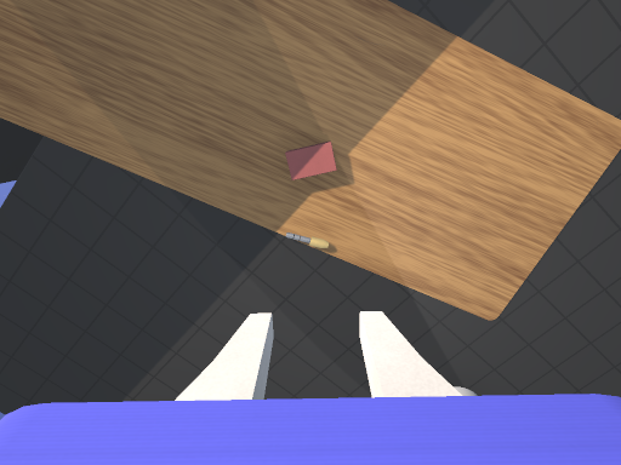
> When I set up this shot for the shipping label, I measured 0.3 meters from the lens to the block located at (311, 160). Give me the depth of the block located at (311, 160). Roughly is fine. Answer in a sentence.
I'll go with the given 0.3 meters.
